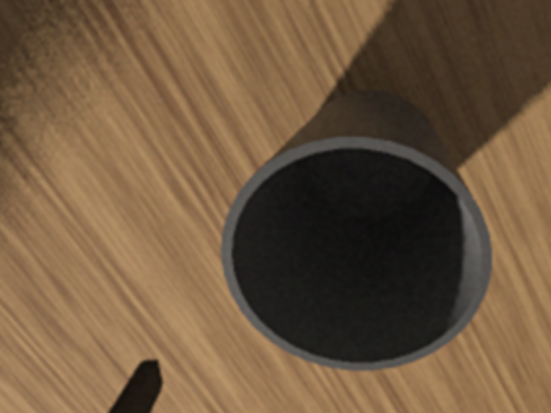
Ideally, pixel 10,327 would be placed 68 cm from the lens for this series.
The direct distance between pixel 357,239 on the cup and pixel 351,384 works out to 9 cm.
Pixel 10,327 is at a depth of 33 cm.
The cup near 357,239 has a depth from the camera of 26 cm.
